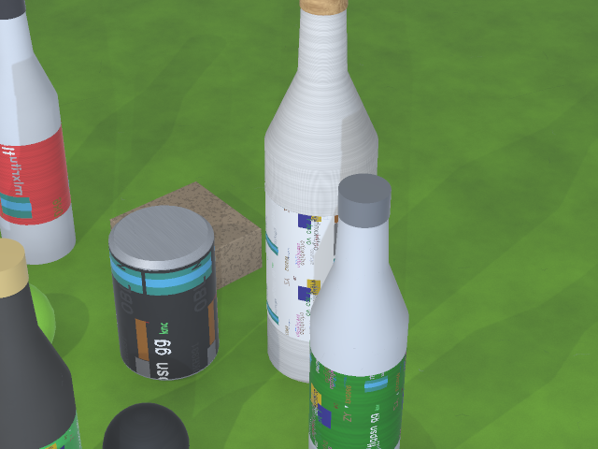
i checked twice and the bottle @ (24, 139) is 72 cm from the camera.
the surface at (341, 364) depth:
56 cm.
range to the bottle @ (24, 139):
72 cm.
